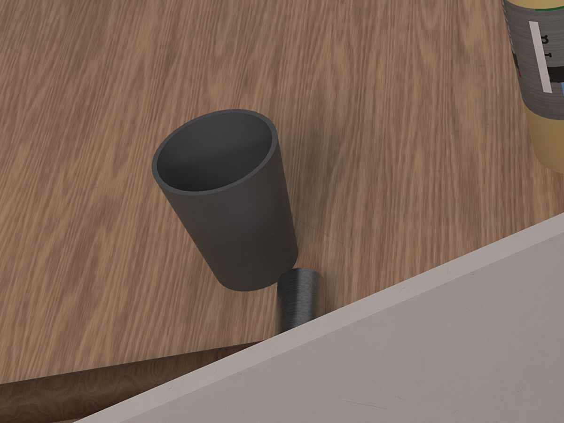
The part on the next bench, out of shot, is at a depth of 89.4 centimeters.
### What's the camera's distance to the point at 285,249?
89.9 centimeters.

